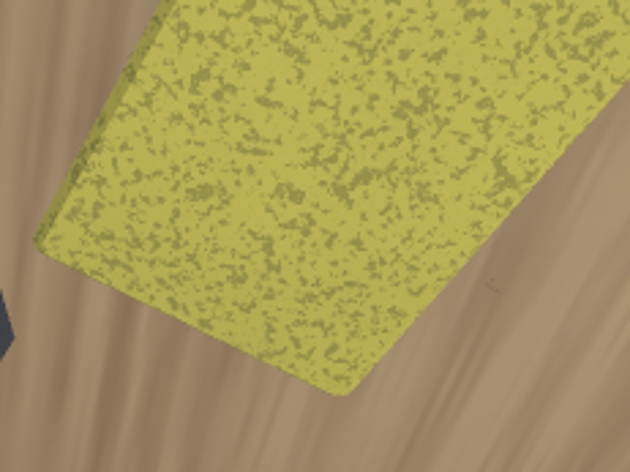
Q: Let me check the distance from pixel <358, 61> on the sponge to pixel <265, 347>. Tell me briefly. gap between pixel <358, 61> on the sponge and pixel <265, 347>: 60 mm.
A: 60 mm
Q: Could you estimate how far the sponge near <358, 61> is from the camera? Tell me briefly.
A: 131 mm.
